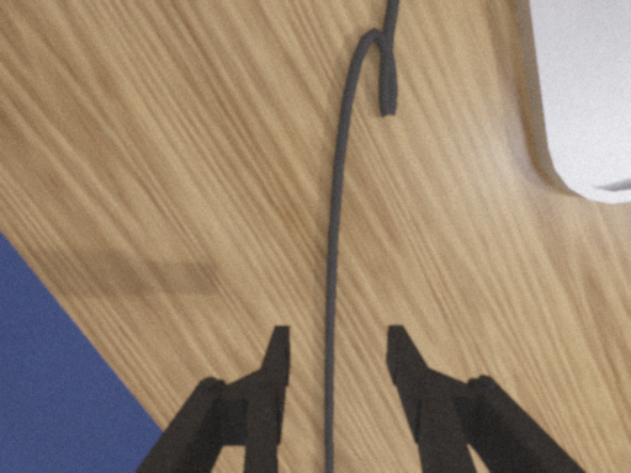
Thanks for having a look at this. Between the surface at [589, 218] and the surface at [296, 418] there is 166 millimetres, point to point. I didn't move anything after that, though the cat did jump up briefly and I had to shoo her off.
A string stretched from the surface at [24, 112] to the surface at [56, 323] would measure 929 millimetres.
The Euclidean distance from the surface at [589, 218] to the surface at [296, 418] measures 166 millimetres.
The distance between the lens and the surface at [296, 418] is 192 millimetres.
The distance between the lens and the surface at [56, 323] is 896 millimetres.
